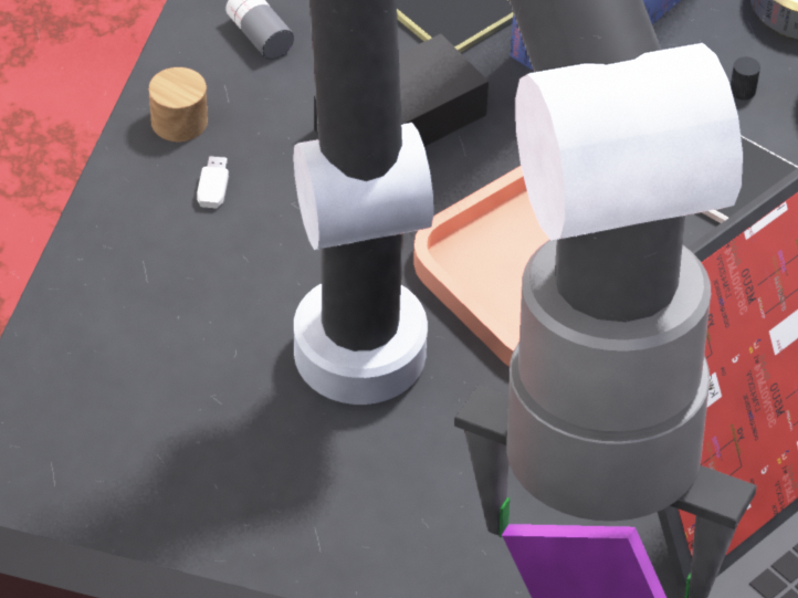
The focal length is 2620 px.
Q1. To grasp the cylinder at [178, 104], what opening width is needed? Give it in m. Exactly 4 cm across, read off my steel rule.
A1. 0.04

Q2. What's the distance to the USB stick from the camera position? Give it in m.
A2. 1.88

